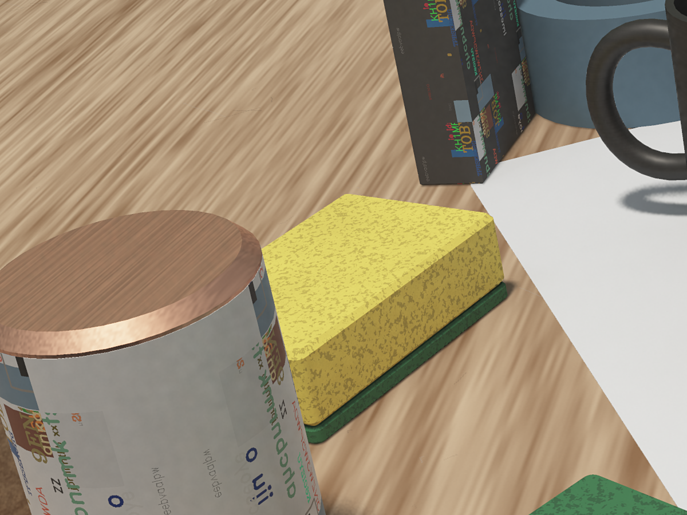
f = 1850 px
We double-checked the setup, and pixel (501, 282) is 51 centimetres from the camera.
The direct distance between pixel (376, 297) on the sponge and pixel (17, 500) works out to 10 centimetres.
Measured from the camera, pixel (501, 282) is 51 centimetres away.
